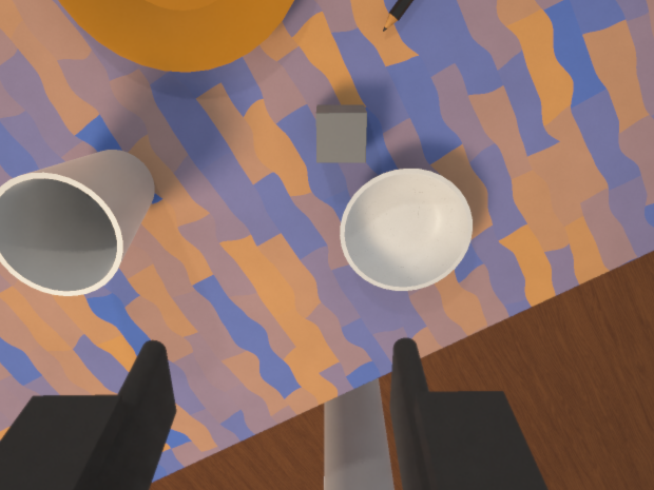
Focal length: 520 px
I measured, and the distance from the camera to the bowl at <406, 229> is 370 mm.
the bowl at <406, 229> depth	370 mm.
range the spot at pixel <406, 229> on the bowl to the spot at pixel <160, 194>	173 mm.
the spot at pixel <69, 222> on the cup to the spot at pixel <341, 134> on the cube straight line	182 mm.
